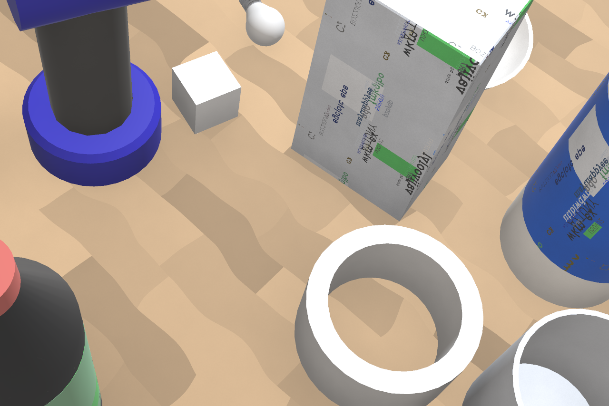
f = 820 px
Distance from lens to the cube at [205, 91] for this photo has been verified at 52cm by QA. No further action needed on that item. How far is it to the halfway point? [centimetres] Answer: 26
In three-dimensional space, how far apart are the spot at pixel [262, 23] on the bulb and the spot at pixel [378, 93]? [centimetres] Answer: 14.6
